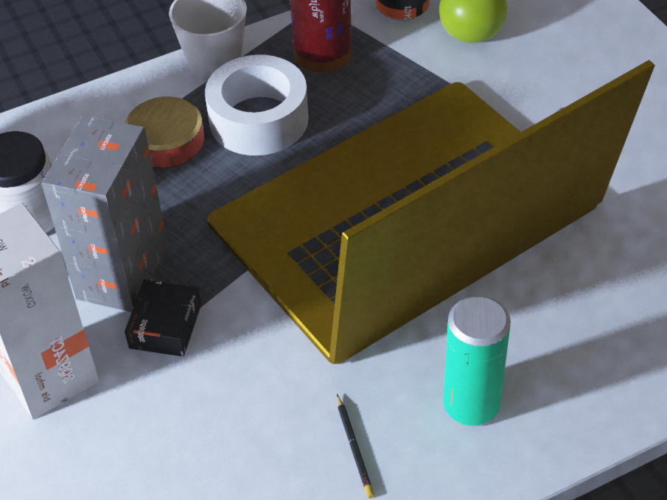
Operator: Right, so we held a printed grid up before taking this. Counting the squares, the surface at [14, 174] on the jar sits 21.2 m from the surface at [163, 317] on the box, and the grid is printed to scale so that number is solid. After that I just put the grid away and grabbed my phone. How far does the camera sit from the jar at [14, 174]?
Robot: Maybe 127.5 centimetres.
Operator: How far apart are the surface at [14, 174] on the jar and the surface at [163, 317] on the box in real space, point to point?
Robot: It looks closer to 21.2 centimetres, so I'd double-check that 21.2 m.
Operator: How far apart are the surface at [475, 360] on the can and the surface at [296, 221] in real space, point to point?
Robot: Roughly 31.2 centimetres.
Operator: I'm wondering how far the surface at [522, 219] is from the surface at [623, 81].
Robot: Straight line: 17 centimetres.
